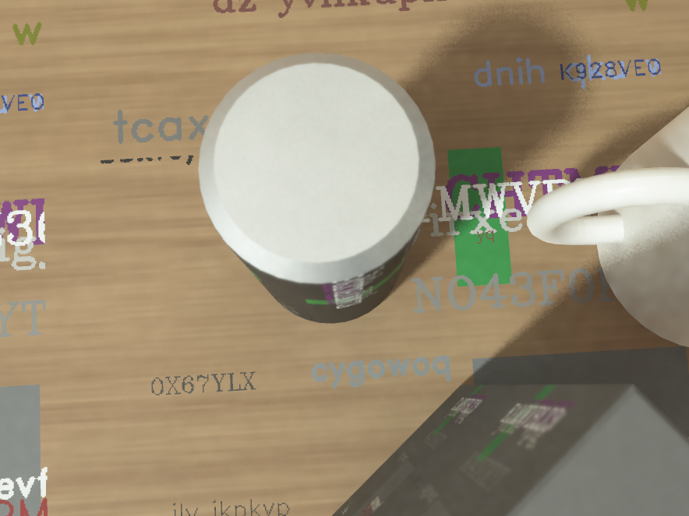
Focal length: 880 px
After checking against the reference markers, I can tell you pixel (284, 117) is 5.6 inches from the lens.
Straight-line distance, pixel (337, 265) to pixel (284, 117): 1 inch.
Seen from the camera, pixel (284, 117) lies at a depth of 5.6 inches.
